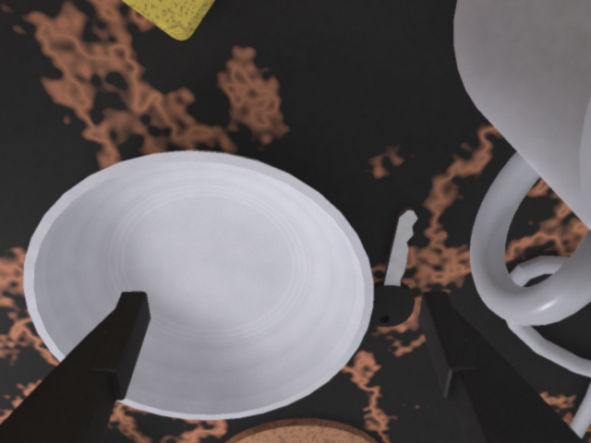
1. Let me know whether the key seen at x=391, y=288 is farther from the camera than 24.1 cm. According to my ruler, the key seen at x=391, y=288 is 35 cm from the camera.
Yes.
